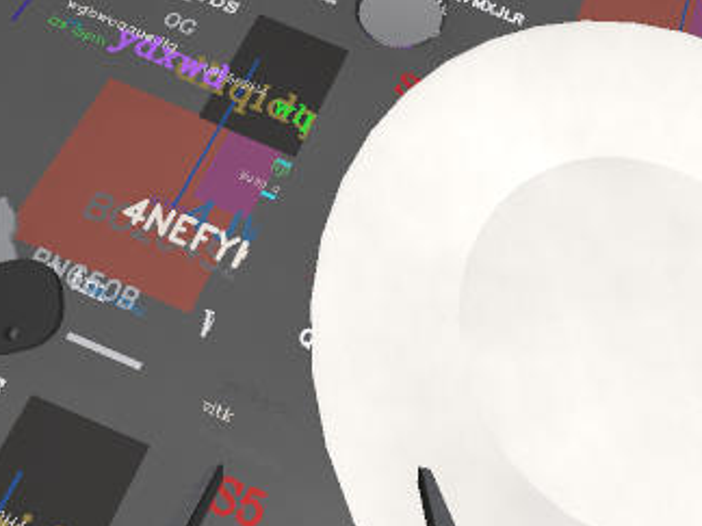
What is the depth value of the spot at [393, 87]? ~18.6 centimeters
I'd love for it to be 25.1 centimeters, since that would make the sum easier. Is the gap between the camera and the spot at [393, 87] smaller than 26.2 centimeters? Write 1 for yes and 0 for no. 1
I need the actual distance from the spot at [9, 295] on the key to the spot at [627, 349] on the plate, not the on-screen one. ~19.5 centimeters
